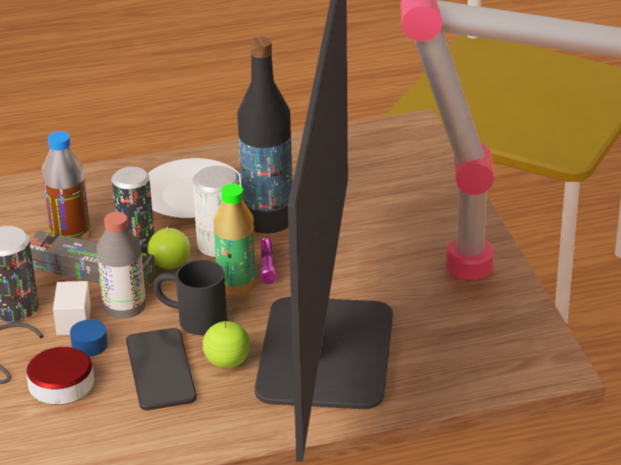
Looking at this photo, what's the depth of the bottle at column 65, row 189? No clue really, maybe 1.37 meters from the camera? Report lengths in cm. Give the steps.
Physical size ~ 5.8 cm
Endpoints: (44, 189), (85, 184)
Size in pixels = sqrt((85 - 44)**2 + (189 - 184)**2) = 41 px
Focal length ~ 1750 px
Distance from the camera = focal length * physical size / size in pixels = 1750 * 5.8 / 41 = 247.6 cm
